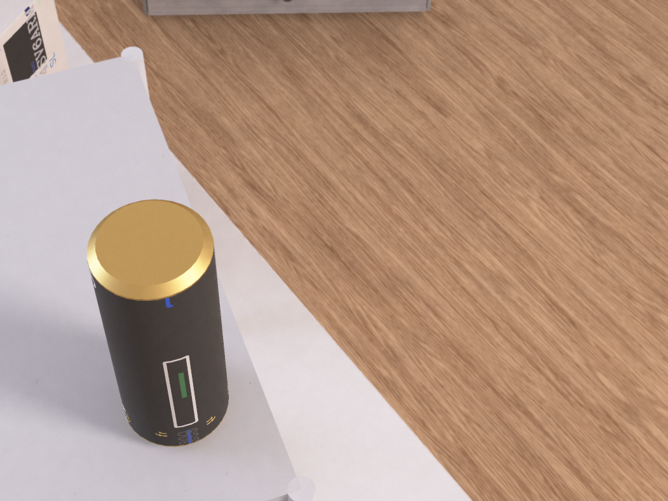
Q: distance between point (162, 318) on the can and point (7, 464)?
approximately 14.4cm
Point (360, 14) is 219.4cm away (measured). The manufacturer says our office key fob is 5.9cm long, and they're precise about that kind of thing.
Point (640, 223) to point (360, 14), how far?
approximately 67.5cm
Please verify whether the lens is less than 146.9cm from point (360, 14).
nope
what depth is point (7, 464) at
approximately 56.3cm
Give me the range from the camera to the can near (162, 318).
approximately 47.9cm
